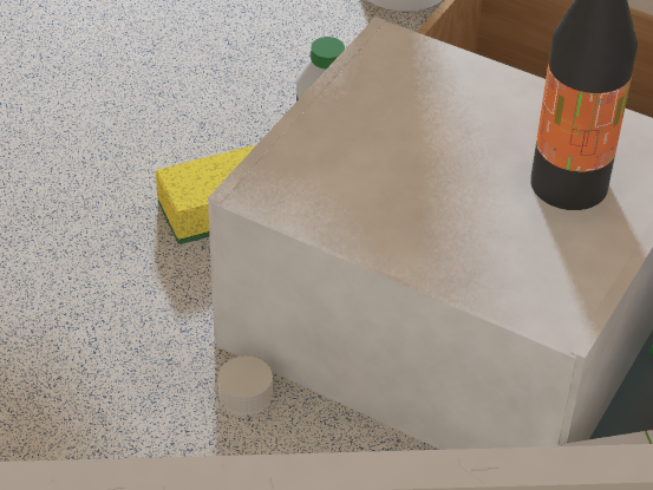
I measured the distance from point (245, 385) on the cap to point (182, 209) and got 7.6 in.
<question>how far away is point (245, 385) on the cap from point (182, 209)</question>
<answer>In the real scene, point (245, 385) on the cap and point (182, 209) are separated by 7.6 in, point to point.</answer>
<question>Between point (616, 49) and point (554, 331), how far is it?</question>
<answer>Going straight from point (554, 331) to point (616, 49) covers 7.9 in.</answer>
